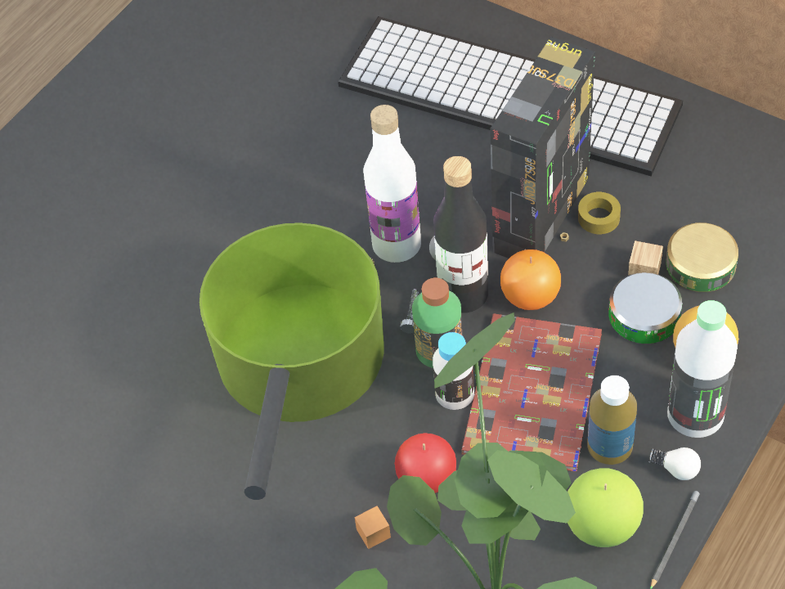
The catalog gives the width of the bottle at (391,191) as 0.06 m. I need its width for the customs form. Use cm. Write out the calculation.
Actual span ≈ 6.0 cm (your figure)
No estimate is needed, so the answer is 6.0 cm.
